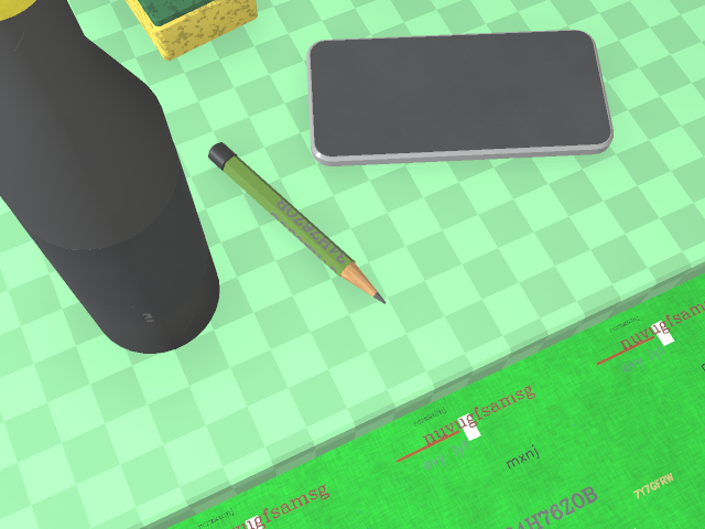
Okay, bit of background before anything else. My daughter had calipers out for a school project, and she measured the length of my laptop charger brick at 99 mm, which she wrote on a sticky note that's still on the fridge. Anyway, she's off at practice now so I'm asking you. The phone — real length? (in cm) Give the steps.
Depth ≈ 45.1 cm
Edge pixels: (308, 104), (605, 90)
Size in pixels = √((605 - 308)² + (104 - 90)²) = 297 px
Focal length ≈ 880 px
Actual size = depth × size in pixels / focal length = 45.1 × 297 / 880 = 15.2 cm
